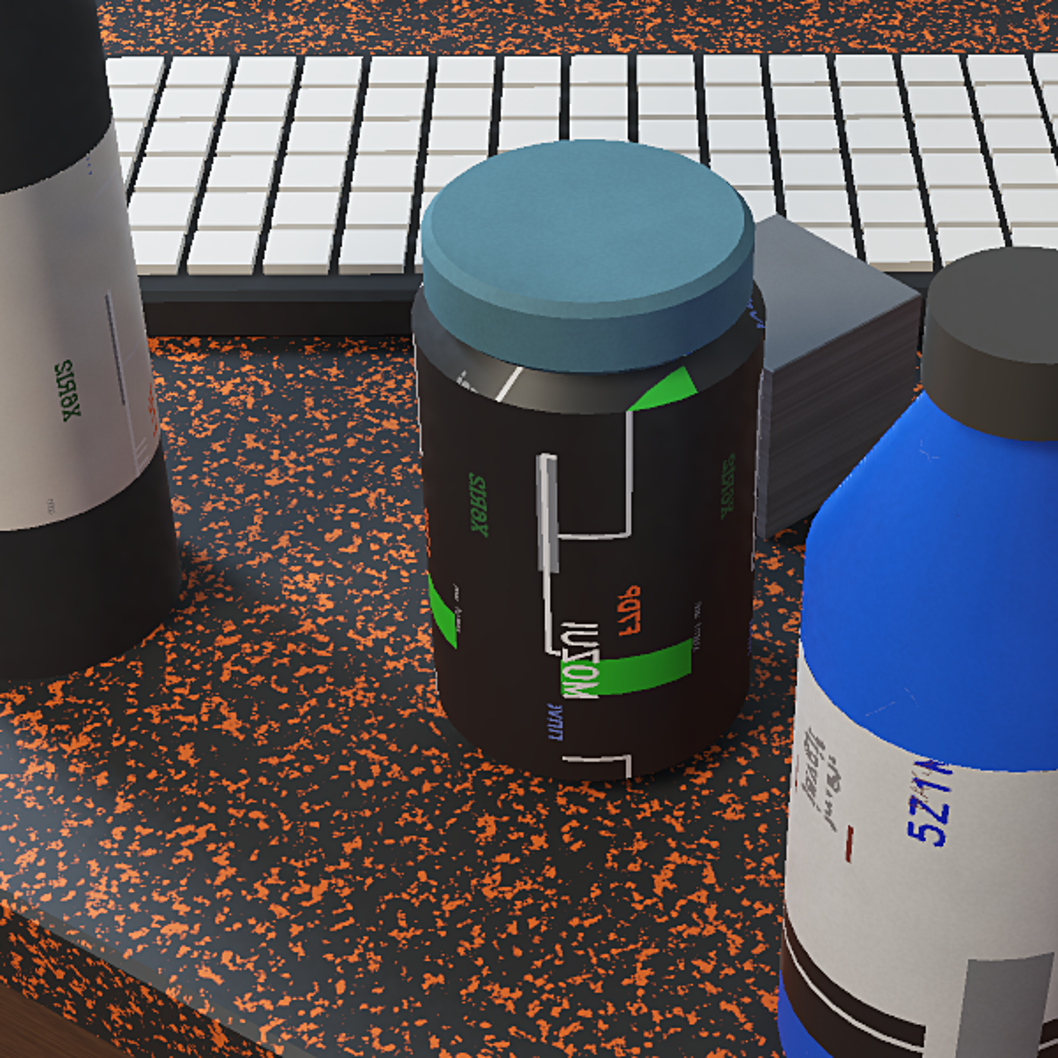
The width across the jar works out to 6 cm.
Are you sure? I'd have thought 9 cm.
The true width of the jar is 6 cm.
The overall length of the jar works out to 12 cm.
